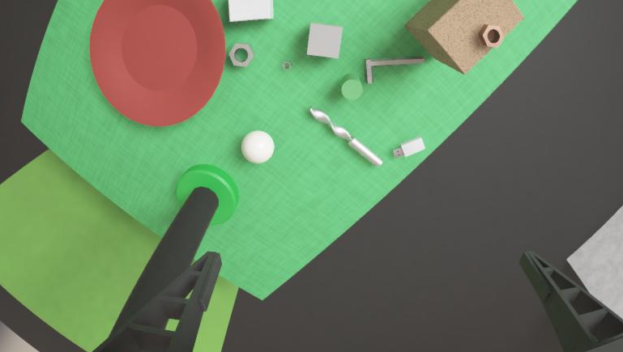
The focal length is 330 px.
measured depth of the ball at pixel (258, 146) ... 37.7 cm
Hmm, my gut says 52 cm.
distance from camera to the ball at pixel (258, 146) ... 37.7 cm
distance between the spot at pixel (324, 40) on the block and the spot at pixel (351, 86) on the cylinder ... 5.8 cm
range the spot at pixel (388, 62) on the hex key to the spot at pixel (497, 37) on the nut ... 13.2 cm
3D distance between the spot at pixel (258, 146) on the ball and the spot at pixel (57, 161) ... 56.5 cm
